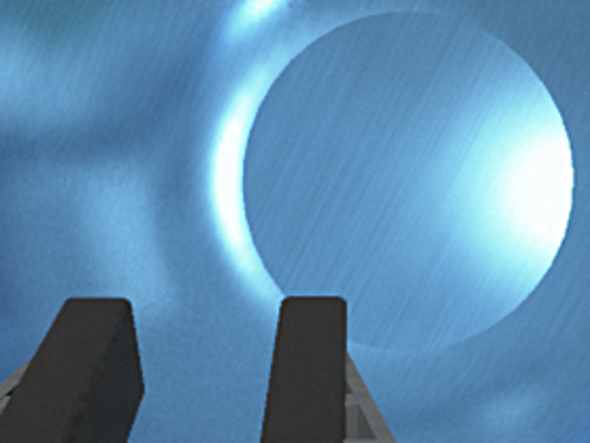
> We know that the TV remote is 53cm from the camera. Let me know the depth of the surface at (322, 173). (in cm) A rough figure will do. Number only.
19
